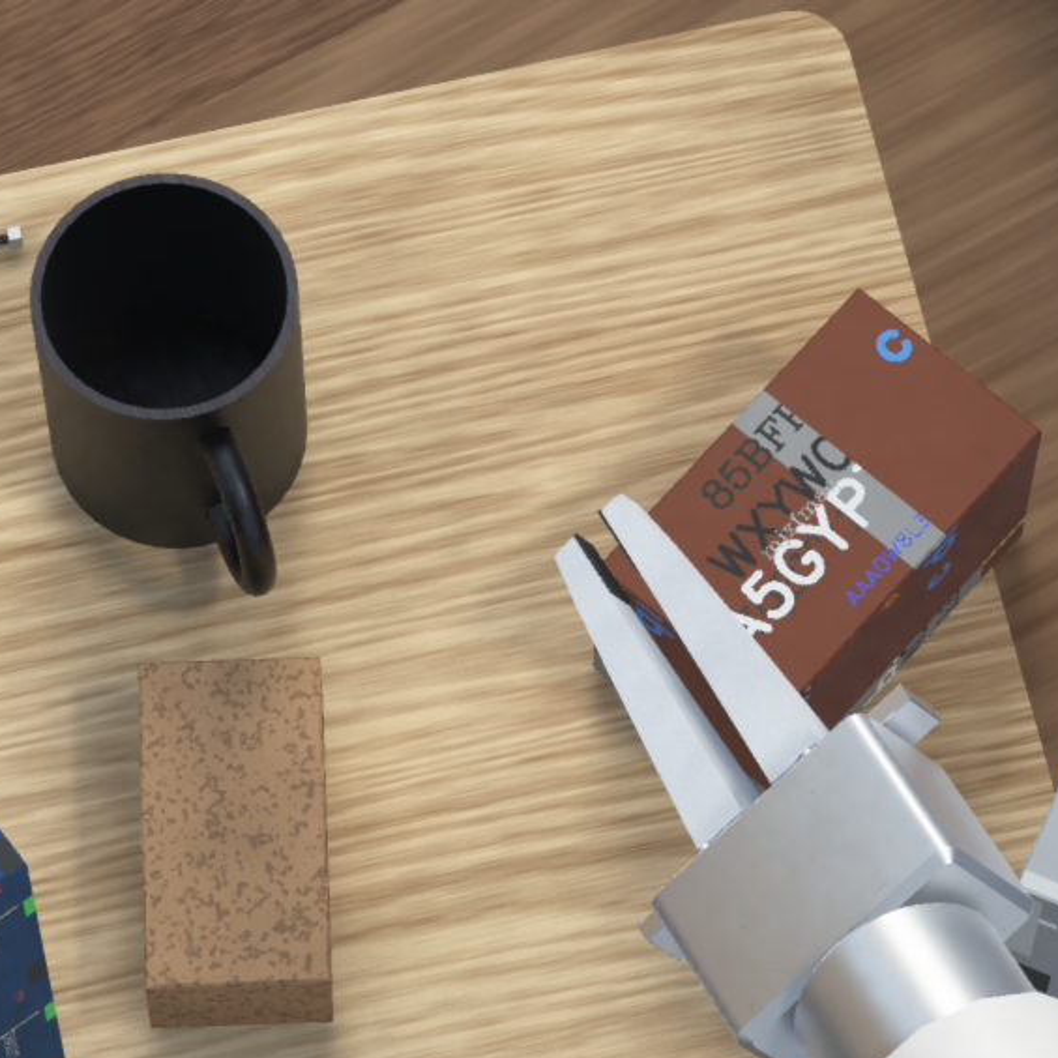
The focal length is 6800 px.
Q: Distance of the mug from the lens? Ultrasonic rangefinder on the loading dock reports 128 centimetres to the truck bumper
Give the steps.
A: Physical size: about 7.3 cm
Opposite edges: (43, 395), (303, 378)
Apparent size = sqrt((303 - 43)^2 + (395 - 378)^2) = 261 px
Depth = focal length * physical size / apparent size = 6800 * 7.3 / 261 = 190.2 cm
